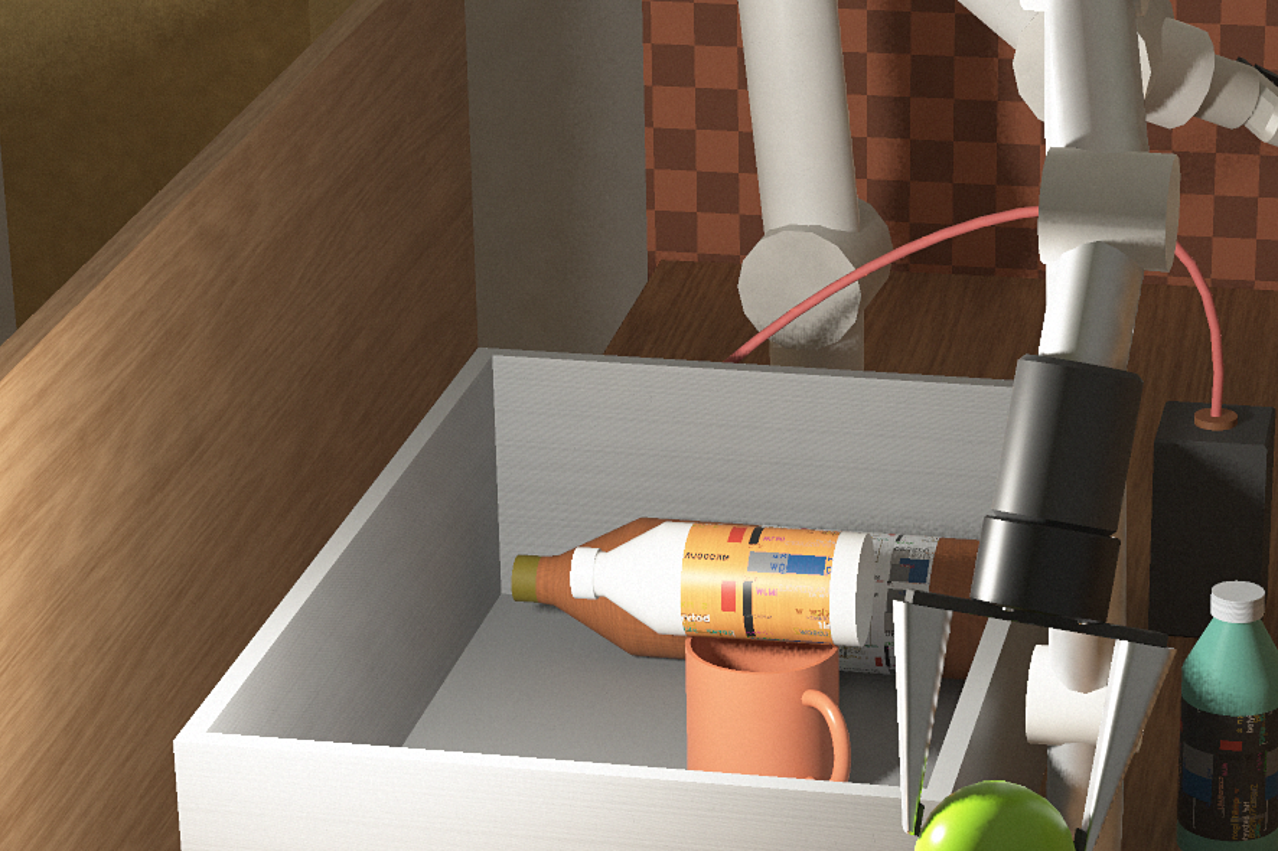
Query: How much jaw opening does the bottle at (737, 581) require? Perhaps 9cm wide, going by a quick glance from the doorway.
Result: Approximately 6cm
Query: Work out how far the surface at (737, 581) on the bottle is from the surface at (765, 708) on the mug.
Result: Approximately 7cm
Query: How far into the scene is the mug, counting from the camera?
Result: Approximately 229cm
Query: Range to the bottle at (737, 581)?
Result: Approximately 228cm
